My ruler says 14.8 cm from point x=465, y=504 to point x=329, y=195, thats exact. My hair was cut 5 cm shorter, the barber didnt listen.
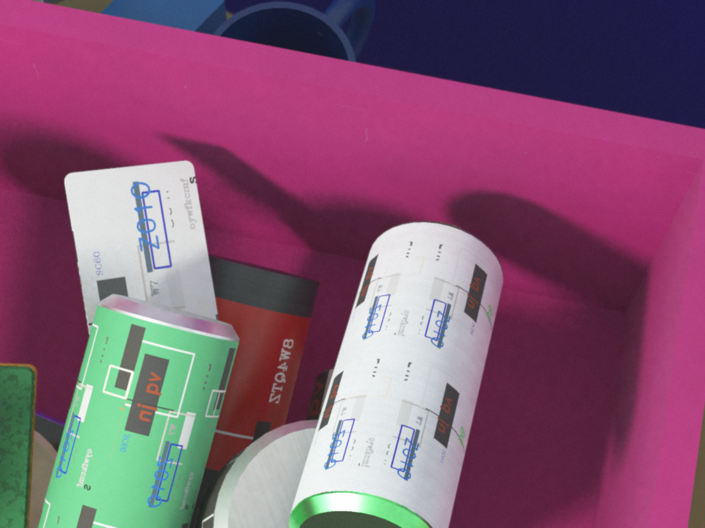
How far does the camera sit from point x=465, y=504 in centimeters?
Point x=465, y=504 is at a depth of 69 cm.
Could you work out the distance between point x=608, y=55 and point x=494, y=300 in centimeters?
The direct distance between point x=608, y=55 and point x=494, y=300 works out to 67.4 cm.
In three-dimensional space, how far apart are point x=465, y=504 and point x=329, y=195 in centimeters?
Measured in 3D, the distance from point x=465, y=504 to point x=329, y=195 is 14.8 cm.
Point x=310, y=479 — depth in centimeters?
The z-distance from the camera to point x=310, y=479 is 53.1 cm.
